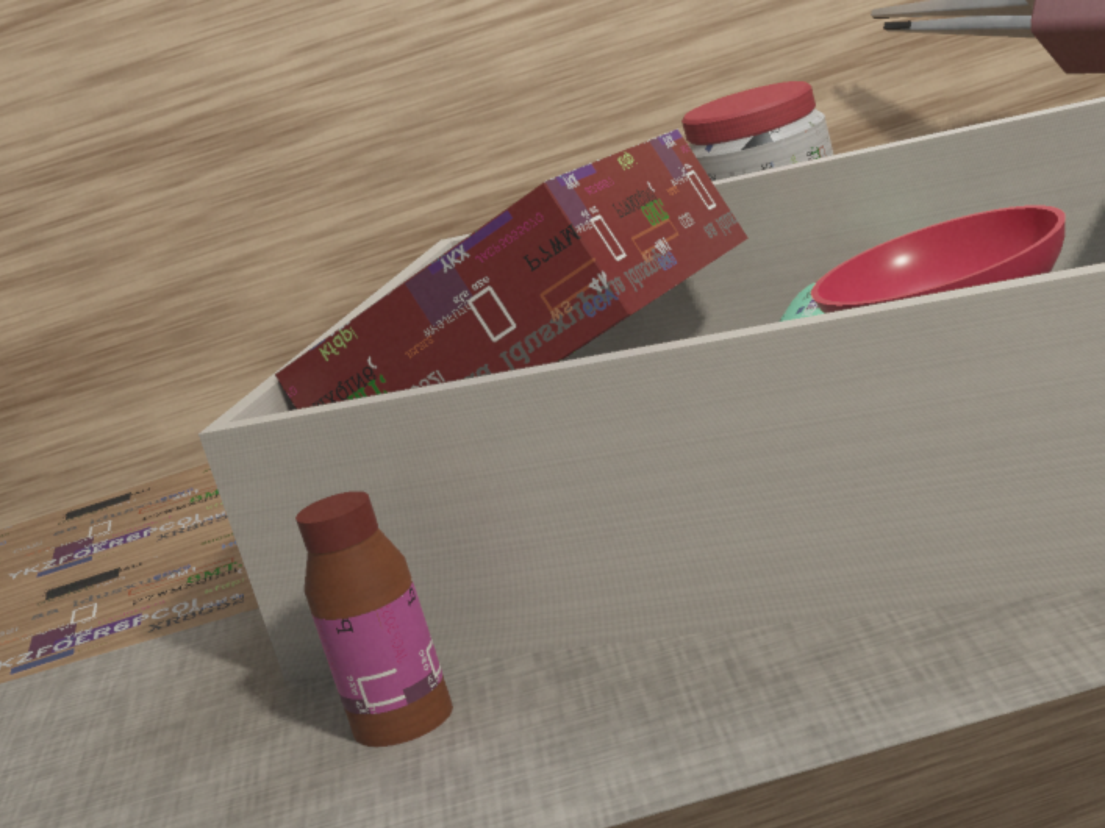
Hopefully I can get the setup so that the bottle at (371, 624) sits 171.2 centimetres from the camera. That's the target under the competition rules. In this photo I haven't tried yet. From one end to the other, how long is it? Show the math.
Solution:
Distance from the camera ≈ 75.3 cm
Edges: (328, 498), (409, 739)
Apparent size = sqrt((409 - 328)^2 + (739 - 498)^2) = 254 px
Focal length ≈ 1910 px
True size = distance from the camera * apparent size / focal length = 75.3 * 254 / 1910 = 10.0 cm
